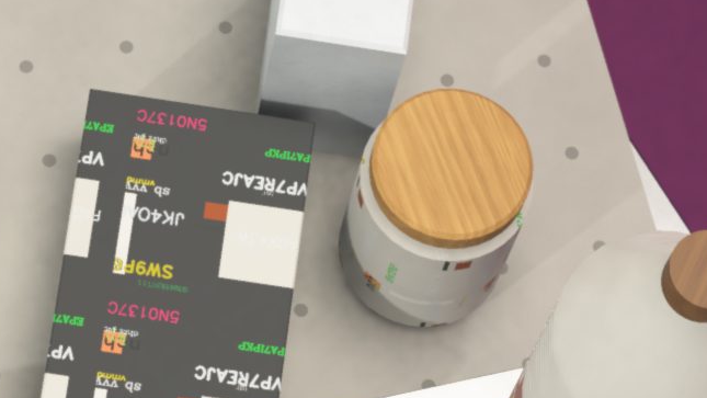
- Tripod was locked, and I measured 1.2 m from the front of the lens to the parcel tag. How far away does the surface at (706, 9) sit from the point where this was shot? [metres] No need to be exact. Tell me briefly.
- About 2 m.
